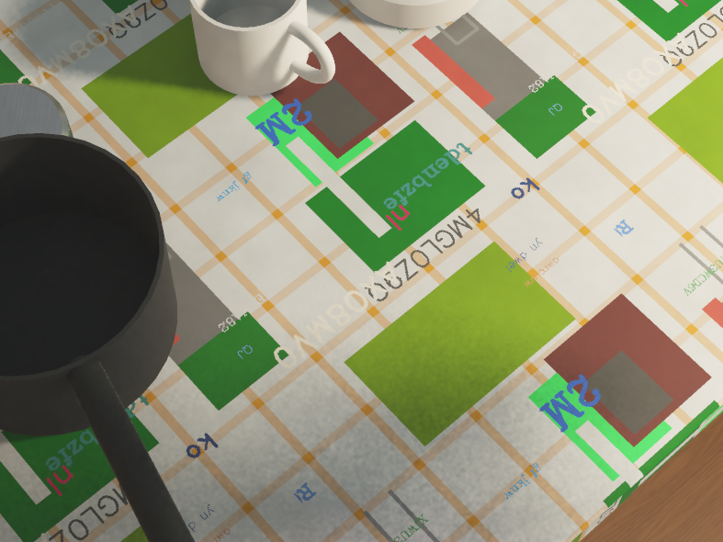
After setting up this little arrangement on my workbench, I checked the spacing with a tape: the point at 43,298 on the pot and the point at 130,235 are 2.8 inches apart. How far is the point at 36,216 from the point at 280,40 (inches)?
8 inches
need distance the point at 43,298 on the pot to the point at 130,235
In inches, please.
According to the information above, 2.8 inches.
